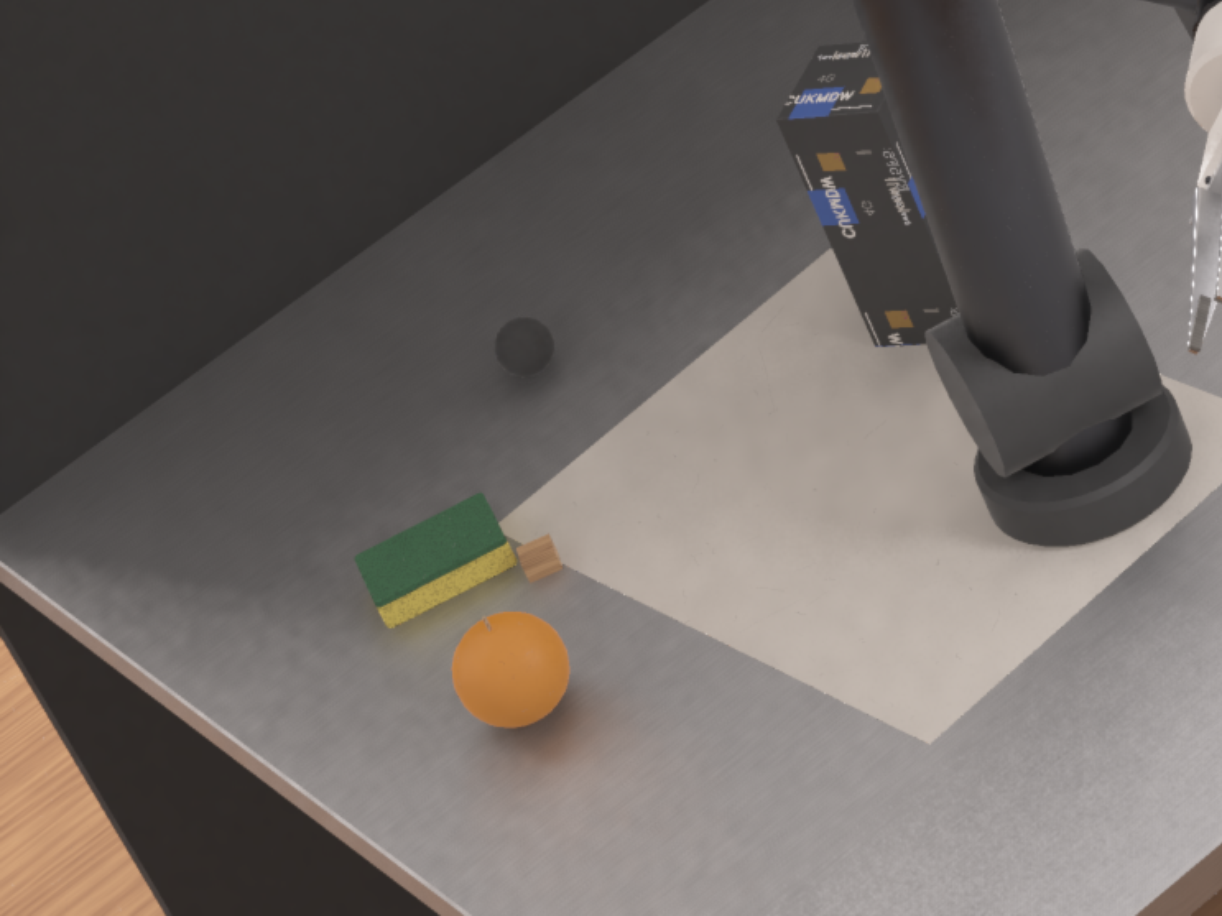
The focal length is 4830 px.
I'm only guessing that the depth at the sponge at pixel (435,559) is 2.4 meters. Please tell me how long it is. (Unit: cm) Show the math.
Depth ≈ 301.5 cm
Edge pixels: (371, 593), (500, 528)
Apparent size = √((500 − 371)² + (593 − 528)²) = 144 px
Actual size = depth × apparent size / focal length = 301.5 × 144 / 4830 = 9.0 cm
